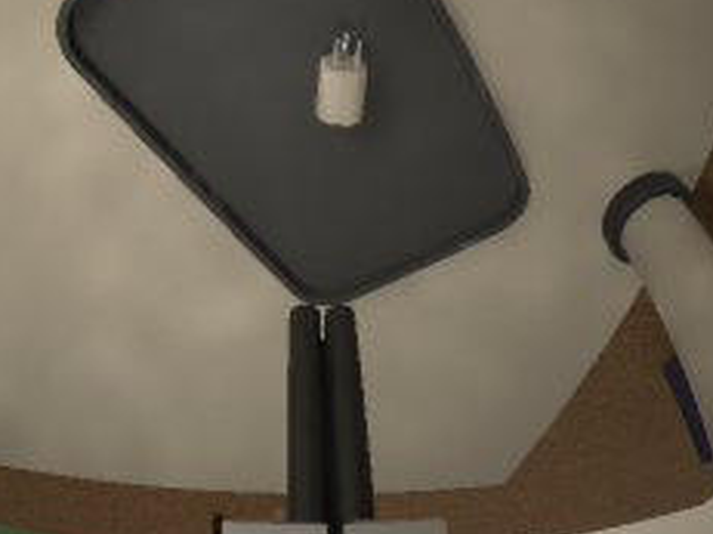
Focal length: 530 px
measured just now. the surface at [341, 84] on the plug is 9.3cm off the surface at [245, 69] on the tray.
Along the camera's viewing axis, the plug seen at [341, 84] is 40.8cm out.
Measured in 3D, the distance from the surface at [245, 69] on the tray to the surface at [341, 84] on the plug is 9.3cm.
